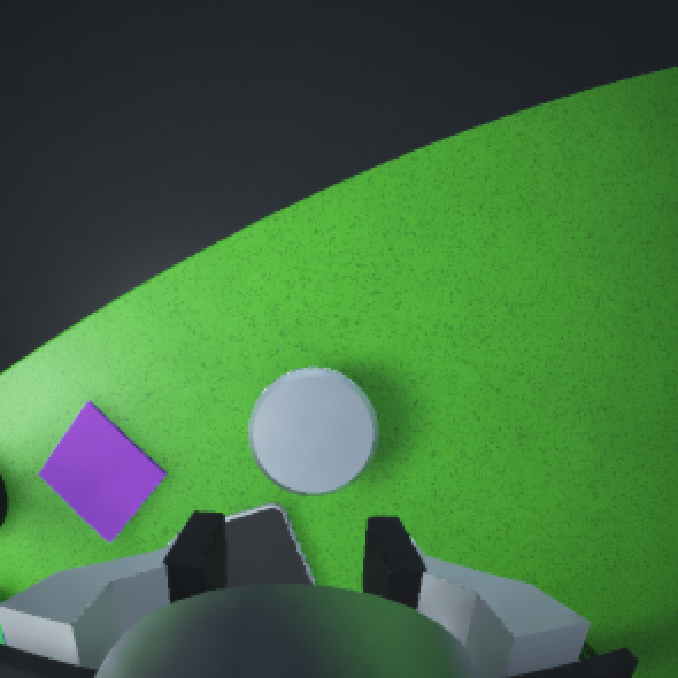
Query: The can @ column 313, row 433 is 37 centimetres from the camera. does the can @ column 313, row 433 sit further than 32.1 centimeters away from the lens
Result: Yep.
